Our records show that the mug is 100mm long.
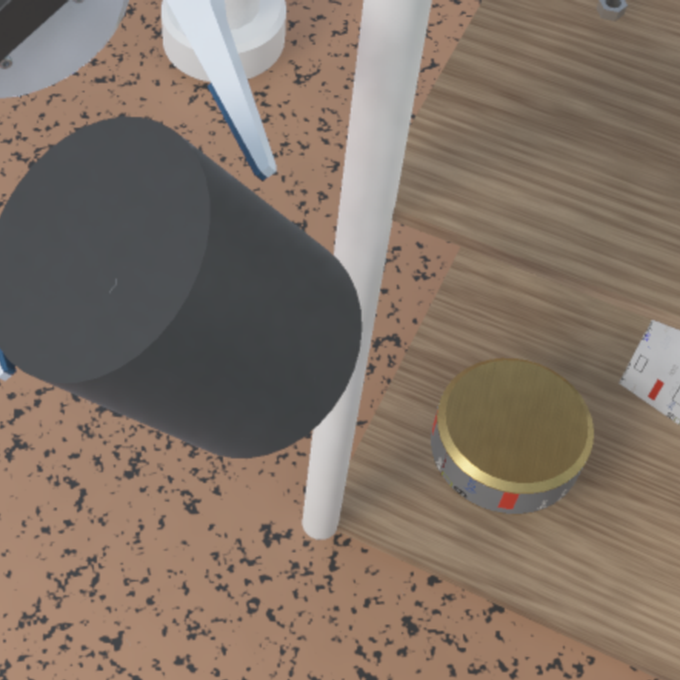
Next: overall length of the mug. 100mm
